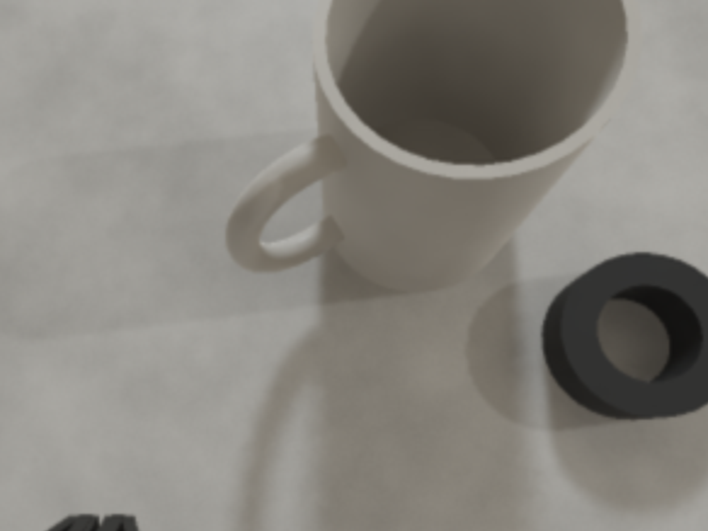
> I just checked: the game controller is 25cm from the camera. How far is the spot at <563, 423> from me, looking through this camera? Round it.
21cm.
